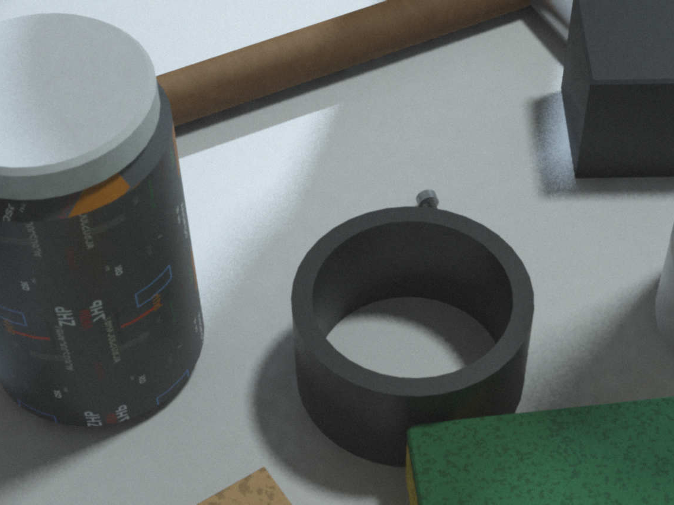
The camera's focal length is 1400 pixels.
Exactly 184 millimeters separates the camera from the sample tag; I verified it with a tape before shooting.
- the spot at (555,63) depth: 684 millimeters
